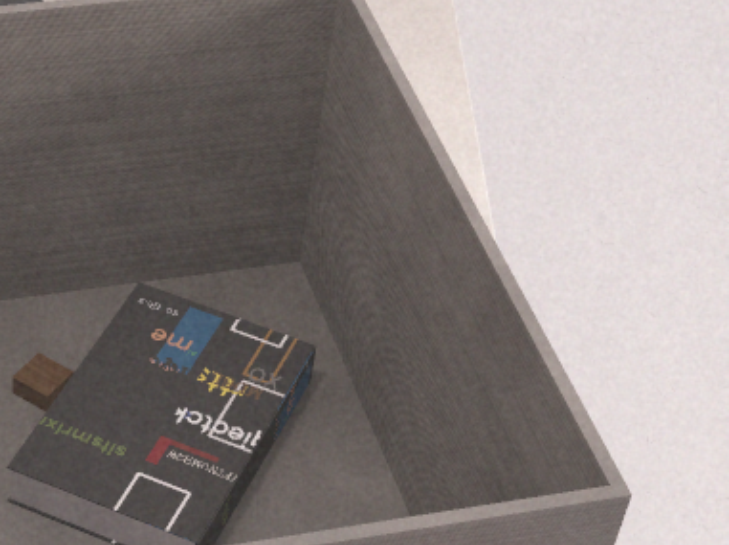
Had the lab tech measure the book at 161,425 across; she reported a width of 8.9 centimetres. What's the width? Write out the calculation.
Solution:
Real size = 8.9 cm (as stated)
So the width is 8.9 cm.
